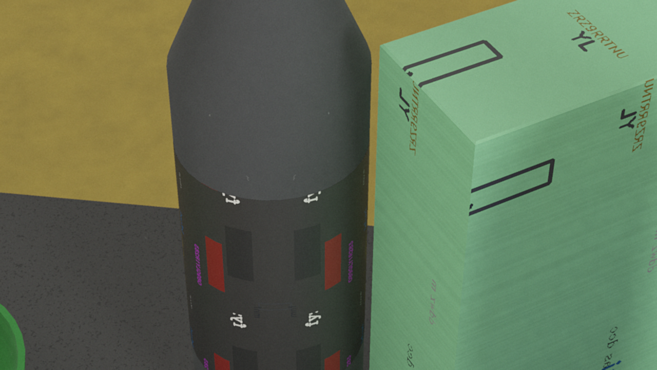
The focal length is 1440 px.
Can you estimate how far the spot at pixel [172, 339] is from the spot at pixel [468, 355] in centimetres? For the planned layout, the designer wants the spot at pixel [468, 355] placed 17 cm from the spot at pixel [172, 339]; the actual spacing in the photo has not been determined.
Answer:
That's roughly 20 cm.
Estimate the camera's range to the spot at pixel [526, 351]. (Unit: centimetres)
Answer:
Maybe 54 cm.
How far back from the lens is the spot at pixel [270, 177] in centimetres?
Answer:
I'd say 52 cm.
